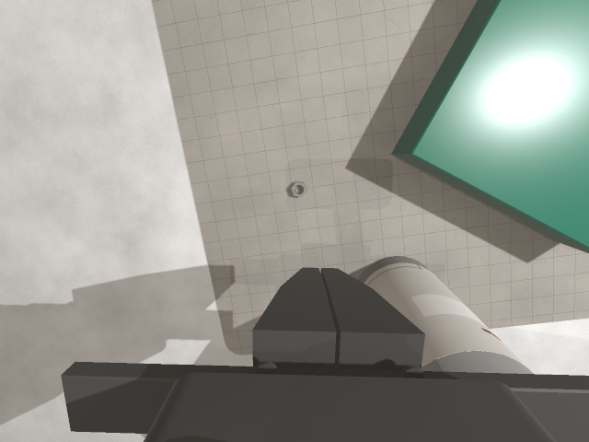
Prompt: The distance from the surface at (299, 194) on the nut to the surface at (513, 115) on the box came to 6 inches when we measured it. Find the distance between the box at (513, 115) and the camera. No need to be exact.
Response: Around 8 inches.

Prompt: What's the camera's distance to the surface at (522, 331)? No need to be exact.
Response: Around 11 inches.

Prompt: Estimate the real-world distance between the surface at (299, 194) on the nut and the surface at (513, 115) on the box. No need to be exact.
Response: 6 inches.

